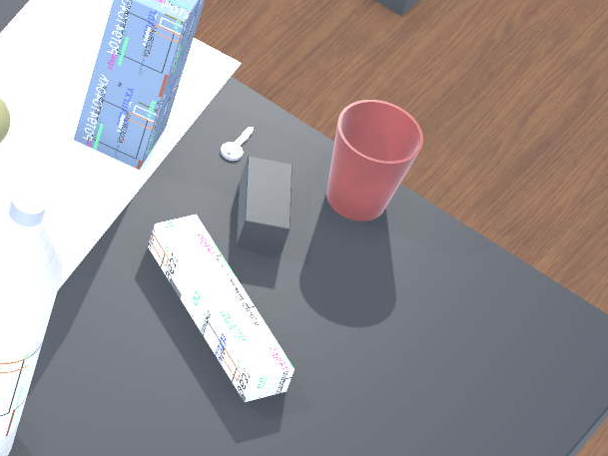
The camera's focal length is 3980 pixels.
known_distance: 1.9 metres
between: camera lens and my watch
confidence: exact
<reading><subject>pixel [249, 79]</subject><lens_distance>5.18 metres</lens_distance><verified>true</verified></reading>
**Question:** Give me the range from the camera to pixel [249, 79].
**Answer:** 5.18 metres.

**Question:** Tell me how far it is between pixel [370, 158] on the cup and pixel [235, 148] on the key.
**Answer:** Approximately 0.16 metres.

